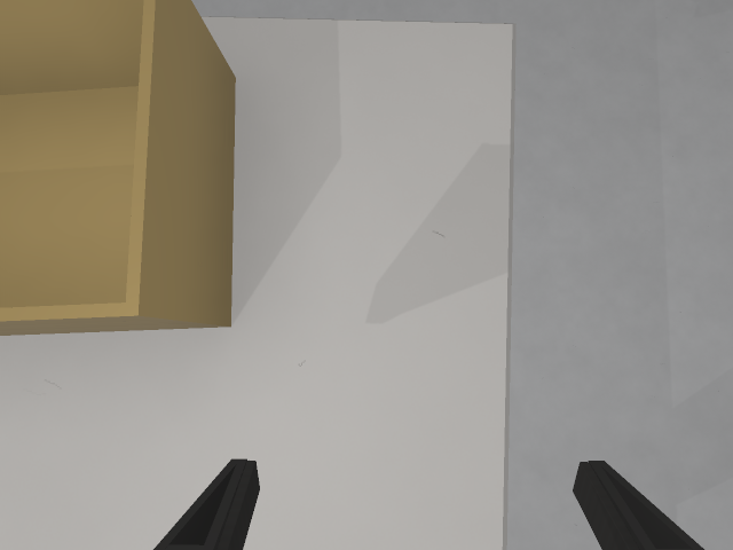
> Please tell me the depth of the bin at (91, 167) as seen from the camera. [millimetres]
That's 160 mm.
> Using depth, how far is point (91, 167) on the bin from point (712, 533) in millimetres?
roughly 976 mm
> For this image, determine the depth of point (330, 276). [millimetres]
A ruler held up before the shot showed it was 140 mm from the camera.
140 mm, as you mentioned.
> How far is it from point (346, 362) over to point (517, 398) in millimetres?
634 mm
